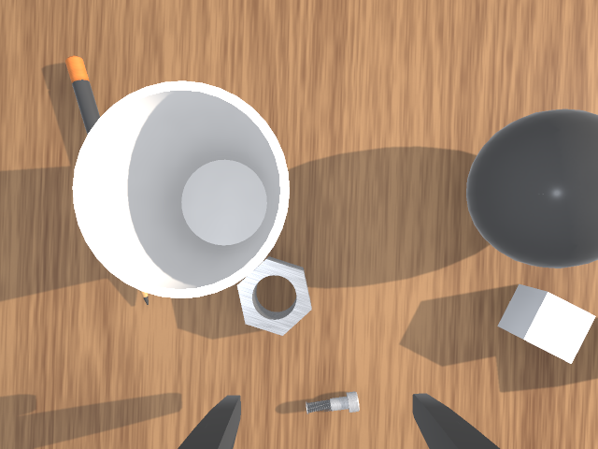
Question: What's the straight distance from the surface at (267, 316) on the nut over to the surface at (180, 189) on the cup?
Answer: about 7.6 centimeters

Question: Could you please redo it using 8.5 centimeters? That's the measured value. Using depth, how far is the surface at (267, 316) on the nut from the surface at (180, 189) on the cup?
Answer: 8.5 centimeters

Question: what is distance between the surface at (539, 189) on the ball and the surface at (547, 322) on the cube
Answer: about 8 centimeters

